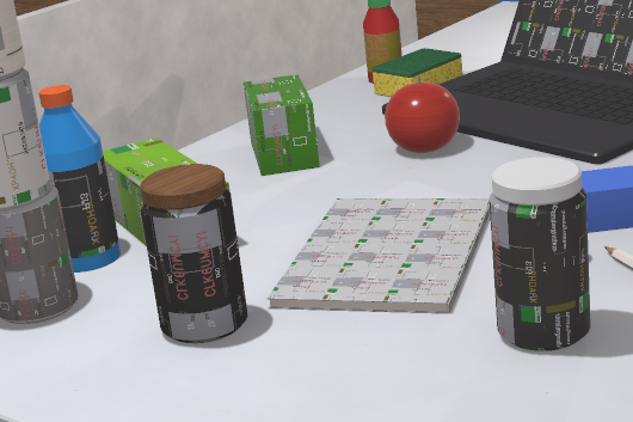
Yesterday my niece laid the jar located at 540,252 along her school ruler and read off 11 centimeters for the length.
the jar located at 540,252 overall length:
11 centimeters.
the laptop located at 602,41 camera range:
120 centimeters.
